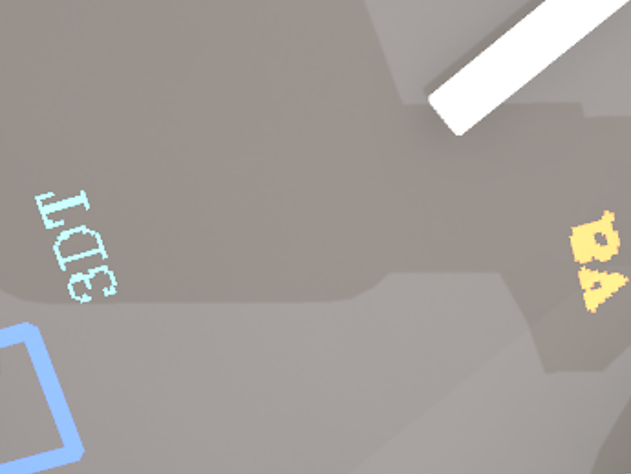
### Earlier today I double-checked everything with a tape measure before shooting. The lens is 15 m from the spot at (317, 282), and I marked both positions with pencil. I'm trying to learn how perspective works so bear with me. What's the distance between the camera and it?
It looks closer to 14.8 centimeters, so I'd double-check that 15 m.

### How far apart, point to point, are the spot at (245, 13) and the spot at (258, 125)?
1.6 centimeters

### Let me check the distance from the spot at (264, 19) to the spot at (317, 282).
4 centimeters

